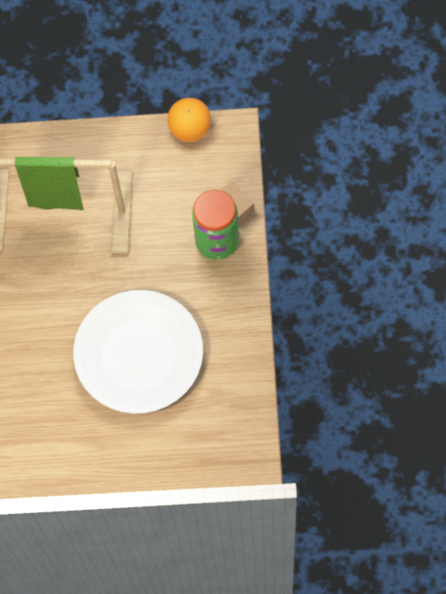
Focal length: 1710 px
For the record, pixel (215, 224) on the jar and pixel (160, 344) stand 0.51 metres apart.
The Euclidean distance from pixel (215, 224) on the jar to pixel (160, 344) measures 0.51 metres.
